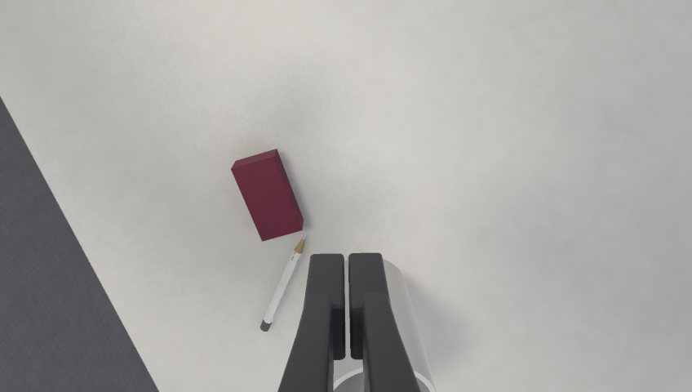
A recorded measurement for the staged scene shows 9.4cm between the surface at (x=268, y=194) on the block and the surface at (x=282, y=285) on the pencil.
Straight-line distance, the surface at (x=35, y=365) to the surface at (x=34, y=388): 3.6cm.
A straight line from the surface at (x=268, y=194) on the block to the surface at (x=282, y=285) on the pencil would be 9.4cm long.
